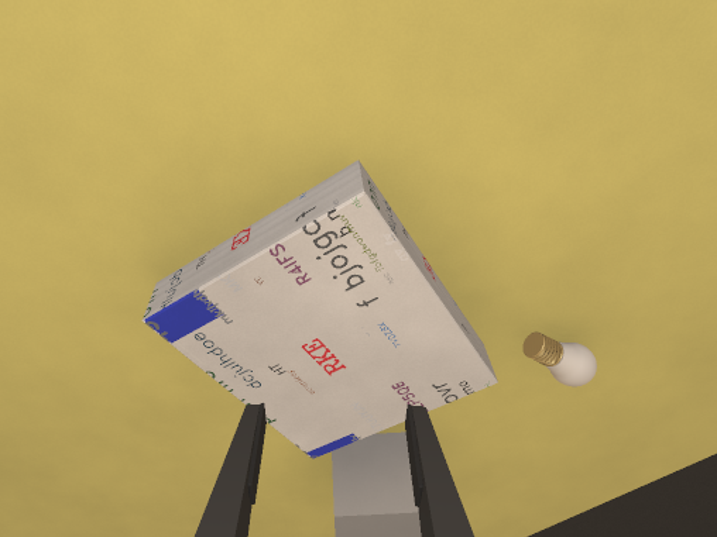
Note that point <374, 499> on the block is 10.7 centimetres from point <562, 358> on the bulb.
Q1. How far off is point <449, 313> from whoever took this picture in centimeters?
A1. 18.9 centimetres

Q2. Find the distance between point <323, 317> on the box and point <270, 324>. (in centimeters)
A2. 2 centimetres

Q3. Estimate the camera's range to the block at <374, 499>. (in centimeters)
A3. 24 centimetres

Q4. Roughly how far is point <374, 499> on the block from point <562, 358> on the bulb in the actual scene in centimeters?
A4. 10.7 centimetres

